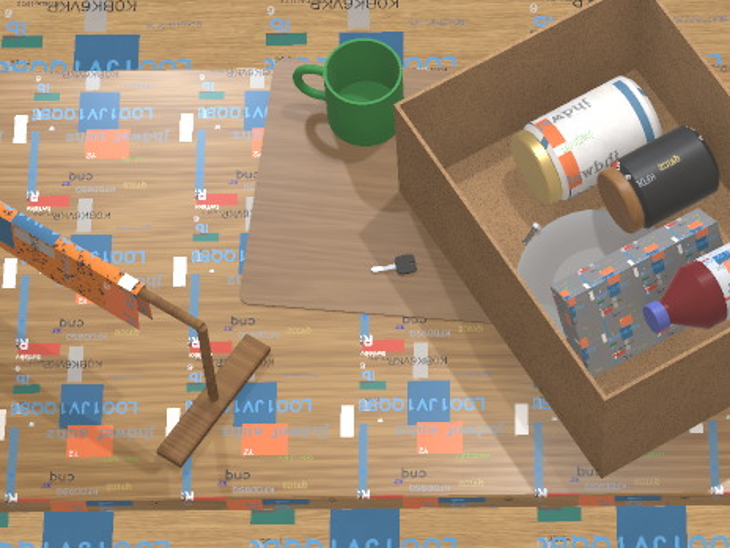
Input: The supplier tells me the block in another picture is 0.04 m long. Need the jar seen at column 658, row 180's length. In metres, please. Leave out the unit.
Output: 0.12
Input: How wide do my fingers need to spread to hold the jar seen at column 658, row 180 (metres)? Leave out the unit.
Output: 0.08
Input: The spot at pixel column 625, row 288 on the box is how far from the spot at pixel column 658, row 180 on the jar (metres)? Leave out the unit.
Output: 0.14
